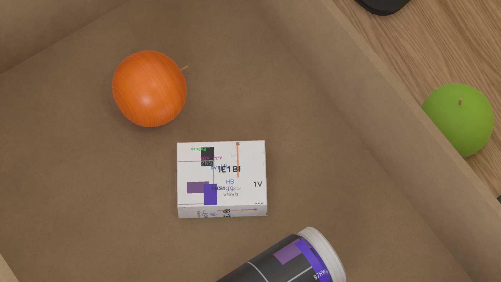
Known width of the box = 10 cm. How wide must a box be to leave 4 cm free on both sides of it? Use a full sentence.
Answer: That would be 18 cm.
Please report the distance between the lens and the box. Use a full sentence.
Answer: The camera depth at the box is 186 cm.
